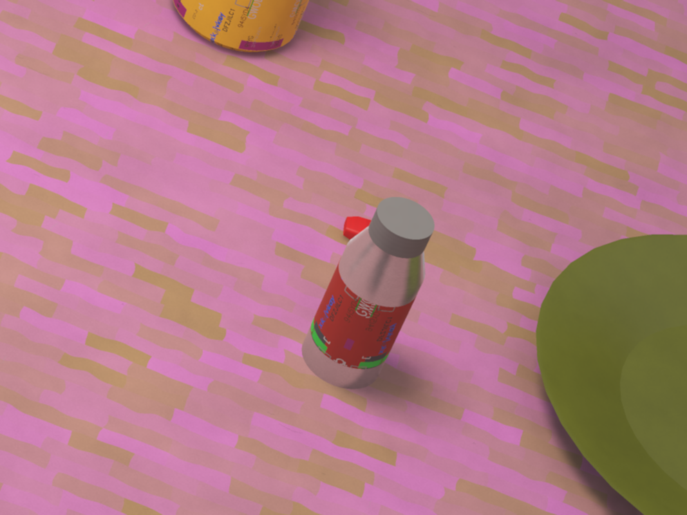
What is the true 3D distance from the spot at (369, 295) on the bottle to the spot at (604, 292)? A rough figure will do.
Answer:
0.2 m
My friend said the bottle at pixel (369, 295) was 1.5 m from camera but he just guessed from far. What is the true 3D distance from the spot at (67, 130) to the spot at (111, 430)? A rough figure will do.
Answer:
0.2 m
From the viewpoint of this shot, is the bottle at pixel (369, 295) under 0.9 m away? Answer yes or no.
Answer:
no
